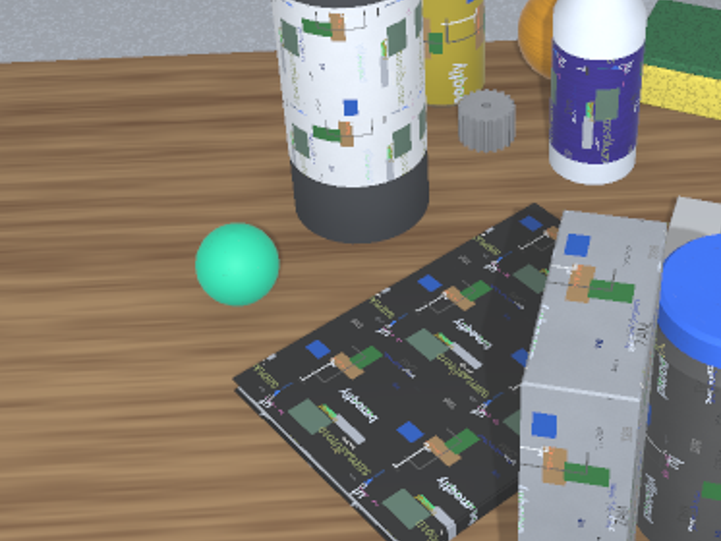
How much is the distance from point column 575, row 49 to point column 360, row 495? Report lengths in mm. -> 269mm
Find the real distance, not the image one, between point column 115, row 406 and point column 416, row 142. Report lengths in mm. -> 206mm
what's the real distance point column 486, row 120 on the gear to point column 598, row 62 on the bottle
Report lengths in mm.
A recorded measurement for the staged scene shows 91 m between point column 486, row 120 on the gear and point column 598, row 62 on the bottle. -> I think there's been a mix-up: it looks like 91mm, not 91 m.
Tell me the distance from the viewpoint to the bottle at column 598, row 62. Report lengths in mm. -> 750mm
